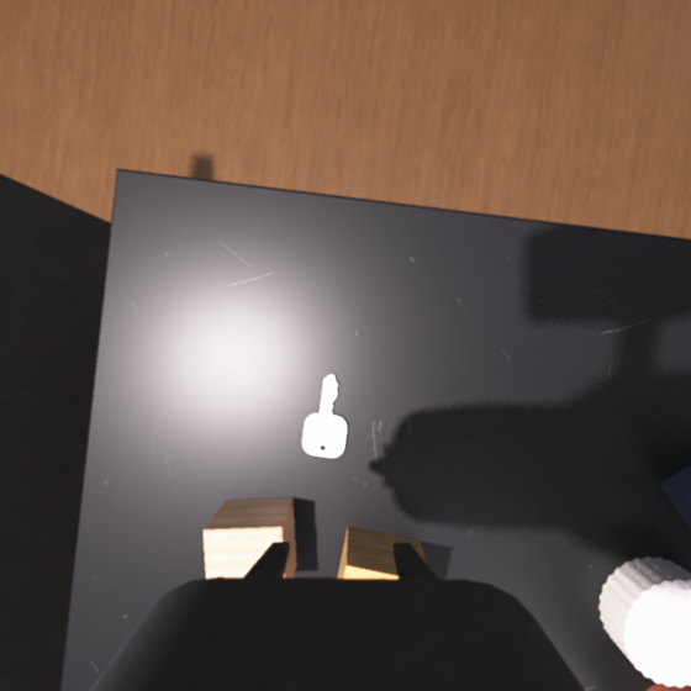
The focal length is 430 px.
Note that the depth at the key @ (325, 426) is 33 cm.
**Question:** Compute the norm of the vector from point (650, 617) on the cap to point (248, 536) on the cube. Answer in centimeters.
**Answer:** About 28.4 cm

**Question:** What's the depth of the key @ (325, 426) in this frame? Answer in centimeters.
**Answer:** 33 cm

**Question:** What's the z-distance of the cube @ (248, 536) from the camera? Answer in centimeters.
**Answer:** About 28.5 cm

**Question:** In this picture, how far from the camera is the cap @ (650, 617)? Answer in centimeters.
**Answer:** About 30.2 cm

